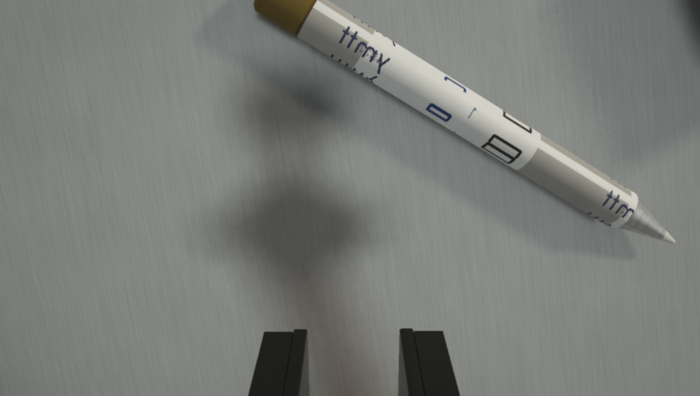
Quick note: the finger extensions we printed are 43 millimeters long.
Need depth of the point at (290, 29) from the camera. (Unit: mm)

169 millimeters

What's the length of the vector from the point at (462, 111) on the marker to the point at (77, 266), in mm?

121 millimeters

